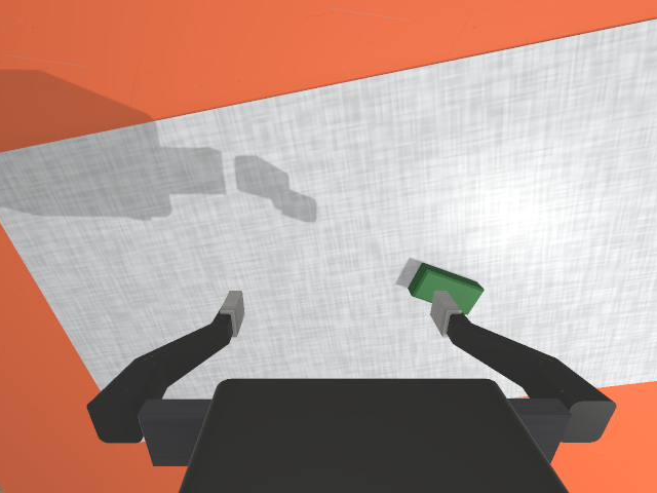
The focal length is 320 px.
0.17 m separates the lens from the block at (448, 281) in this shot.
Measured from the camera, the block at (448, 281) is 0.17 m away.
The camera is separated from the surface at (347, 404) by 0.05 m.
